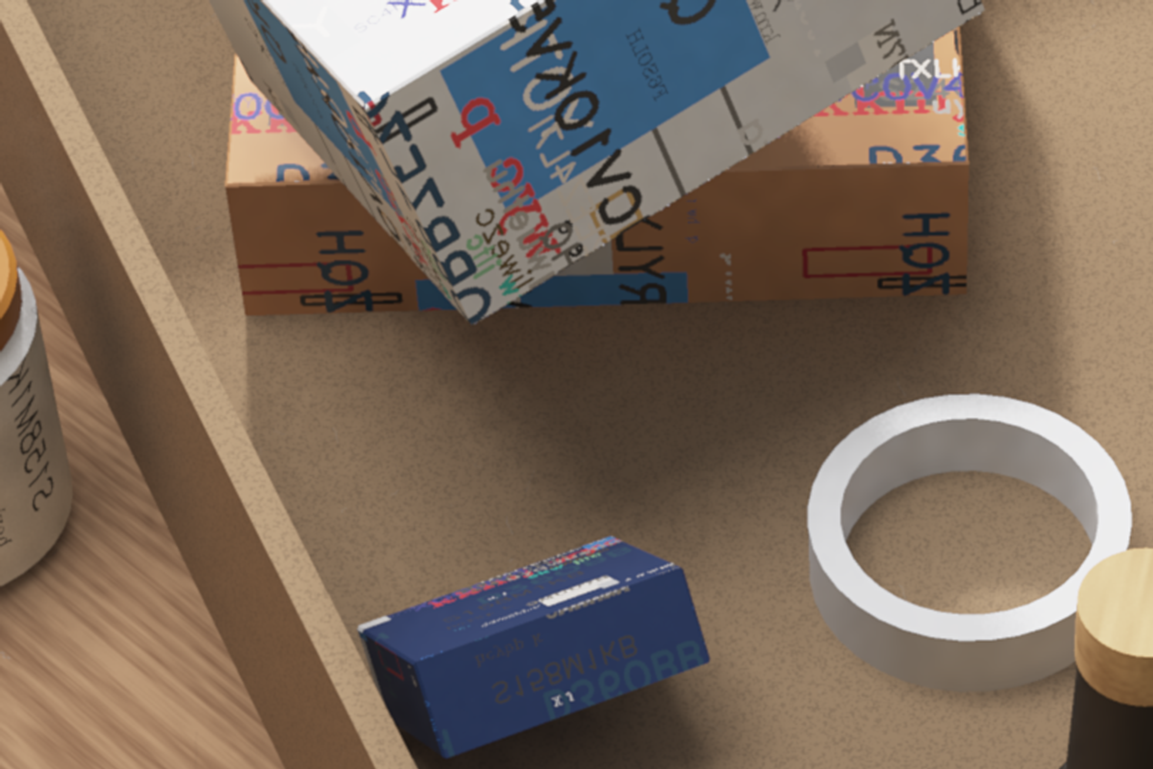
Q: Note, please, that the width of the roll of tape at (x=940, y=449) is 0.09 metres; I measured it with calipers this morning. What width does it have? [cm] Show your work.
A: Physical size ≈ 9.0 cm (as stated)
Answer: 9.0 cm
